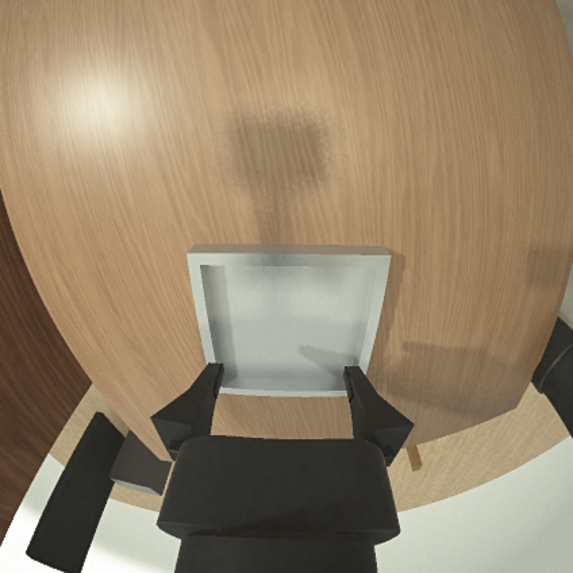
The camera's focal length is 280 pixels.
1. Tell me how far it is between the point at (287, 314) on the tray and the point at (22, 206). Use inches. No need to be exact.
10in.
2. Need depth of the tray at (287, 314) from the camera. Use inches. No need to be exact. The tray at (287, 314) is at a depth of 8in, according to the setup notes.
8in.
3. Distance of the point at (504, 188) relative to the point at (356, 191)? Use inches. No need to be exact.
5in.
